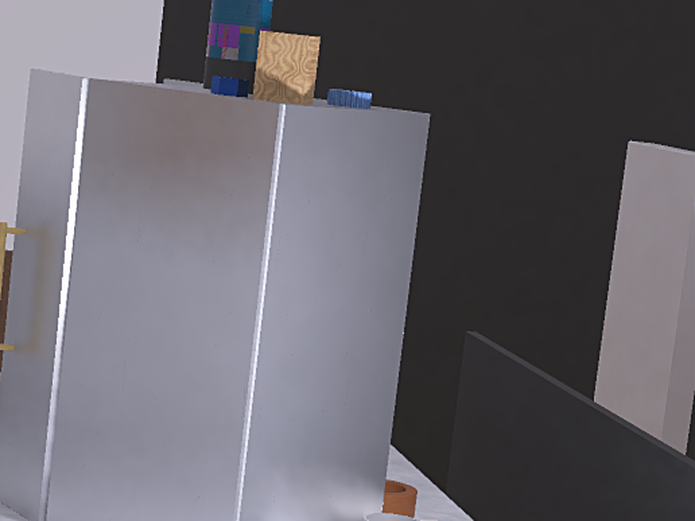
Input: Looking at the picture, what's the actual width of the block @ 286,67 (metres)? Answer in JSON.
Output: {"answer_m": 0.07}
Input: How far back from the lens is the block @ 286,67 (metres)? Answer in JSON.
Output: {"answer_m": 2.5}
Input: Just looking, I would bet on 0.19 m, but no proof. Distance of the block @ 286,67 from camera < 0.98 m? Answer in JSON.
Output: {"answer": false}
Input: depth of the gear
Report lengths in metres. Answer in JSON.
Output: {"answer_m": 2.61}
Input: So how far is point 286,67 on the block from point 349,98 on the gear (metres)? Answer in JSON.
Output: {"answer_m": 0.13}
